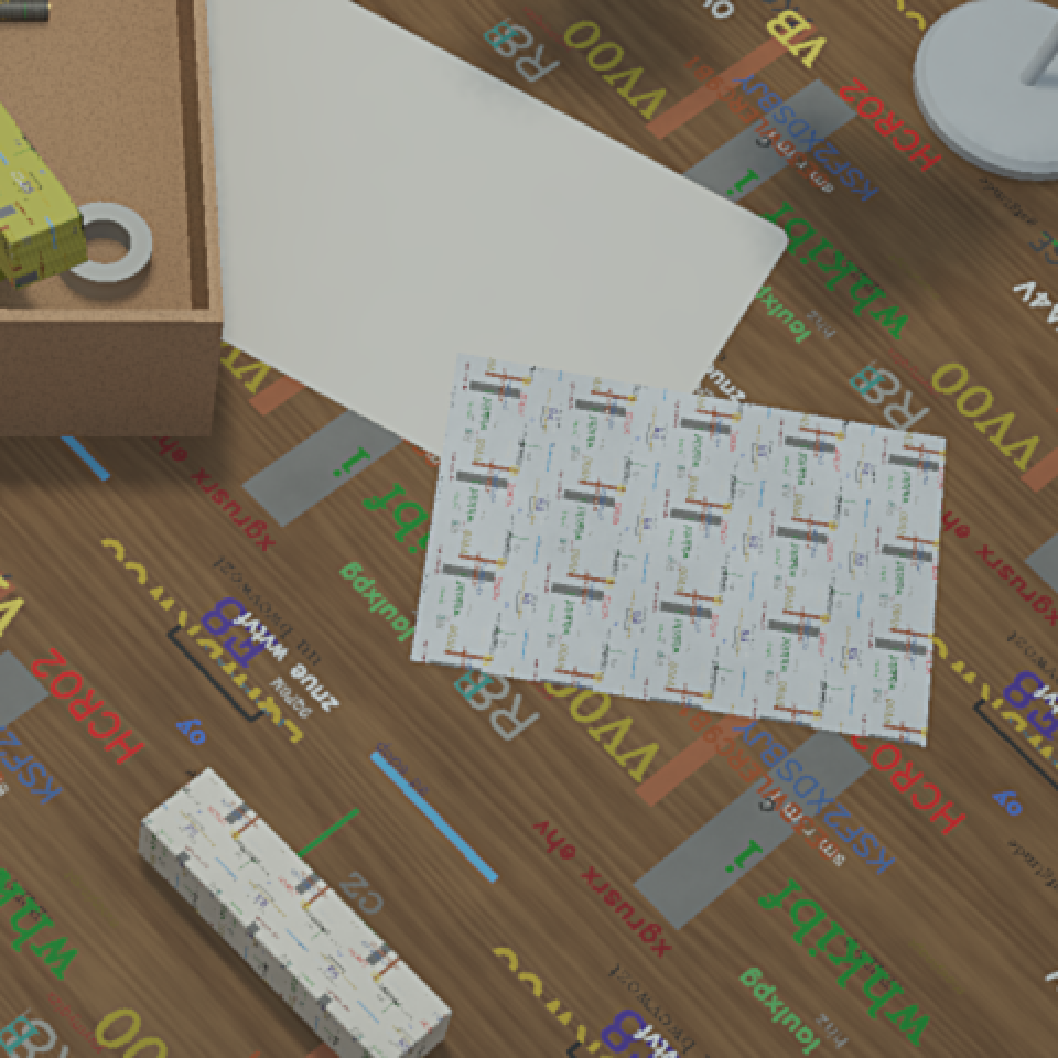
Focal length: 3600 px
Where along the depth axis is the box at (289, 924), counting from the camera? It's 1.89 m away.
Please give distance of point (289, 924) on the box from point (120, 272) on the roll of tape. It's about 0.43 m.
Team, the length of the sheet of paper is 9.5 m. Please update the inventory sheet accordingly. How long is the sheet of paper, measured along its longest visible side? It looks closer to 0.3 m, so I'd double-check that 9.5 m.
